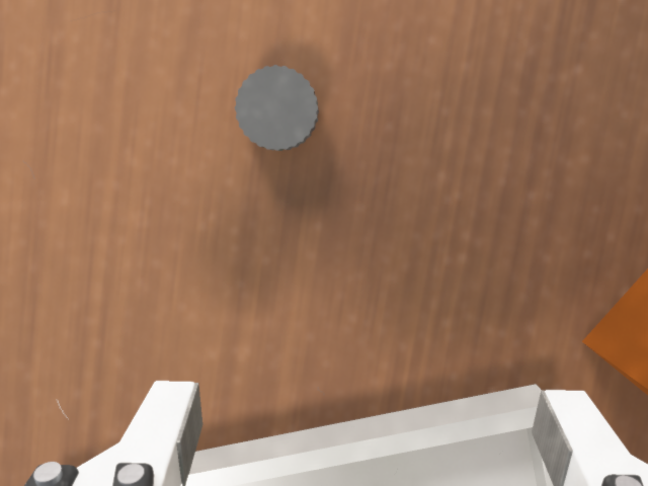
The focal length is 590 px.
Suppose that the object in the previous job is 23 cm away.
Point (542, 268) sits 16.6 cm from the camera.
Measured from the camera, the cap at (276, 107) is 14.8 cm away.
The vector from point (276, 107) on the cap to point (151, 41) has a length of 4.1 cm.
